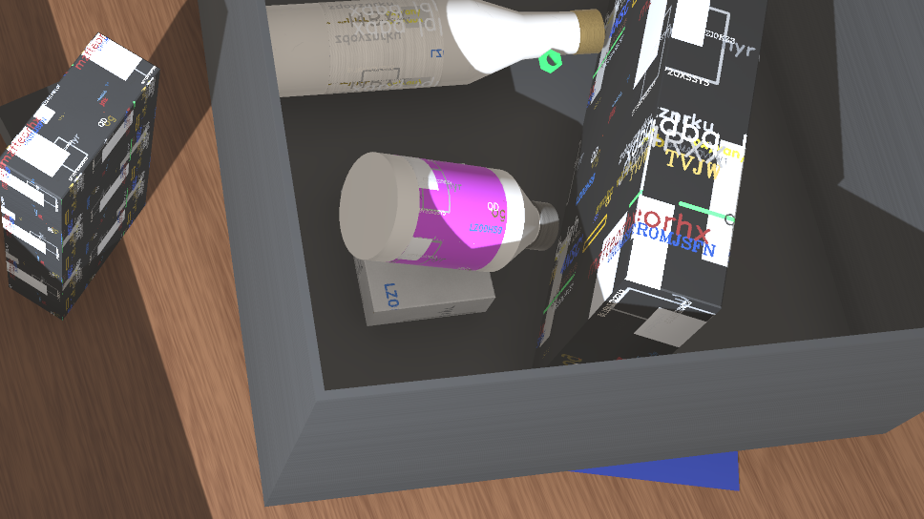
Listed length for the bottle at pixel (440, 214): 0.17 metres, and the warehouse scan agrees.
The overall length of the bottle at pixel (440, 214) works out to 0.17 metres.
